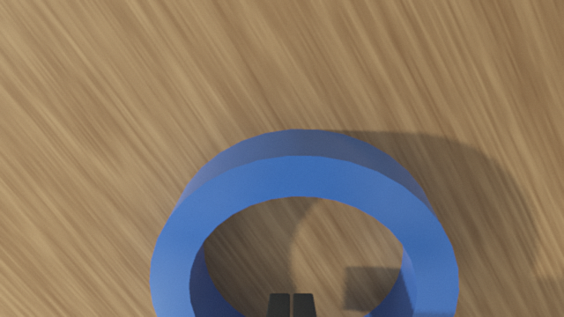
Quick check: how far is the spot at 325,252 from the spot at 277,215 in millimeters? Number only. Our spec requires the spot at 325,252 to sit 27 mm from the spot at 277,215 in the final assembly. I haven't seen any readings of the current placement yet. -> 24
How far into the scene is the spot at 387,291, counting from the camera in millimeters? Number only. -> 180
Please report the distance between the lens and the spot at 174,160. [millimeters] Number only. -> 163
